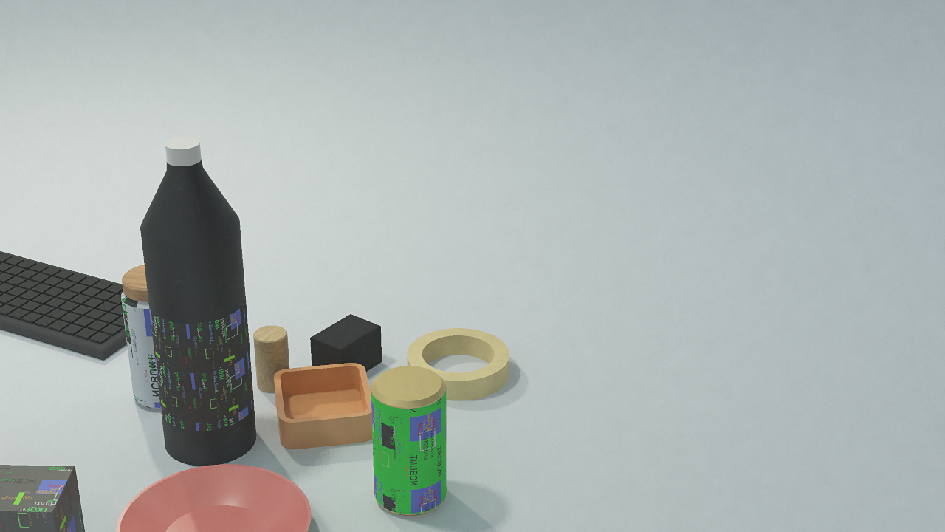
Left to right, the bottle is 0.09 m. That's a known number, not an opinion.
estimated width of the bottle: 0.09 m
